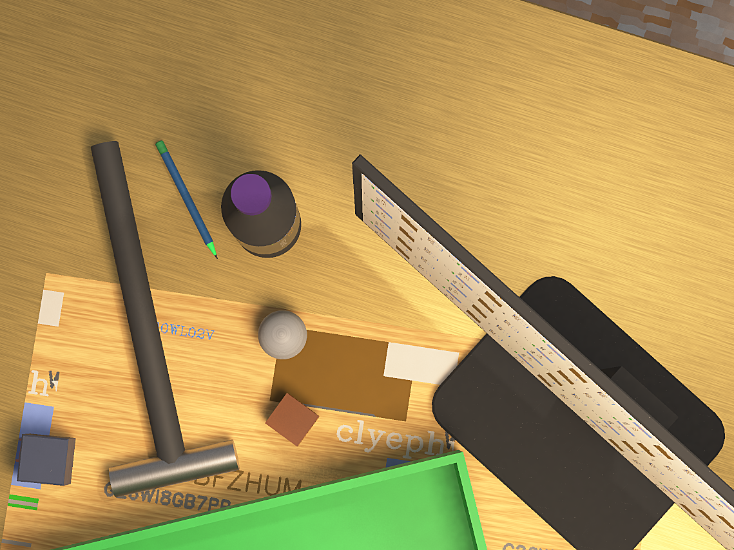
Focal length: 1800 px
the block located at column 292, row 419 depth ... 1555 millimetres.
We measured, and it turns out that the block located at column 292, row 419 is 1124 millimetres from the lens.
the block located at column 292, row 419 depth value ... 1124 millimetres.
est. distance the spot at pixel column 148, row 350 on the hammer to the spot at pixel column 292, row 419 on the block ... 100 millimetres.
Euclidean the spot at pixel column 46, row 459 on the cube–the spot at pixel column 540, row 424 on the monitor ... 310 millimetres.
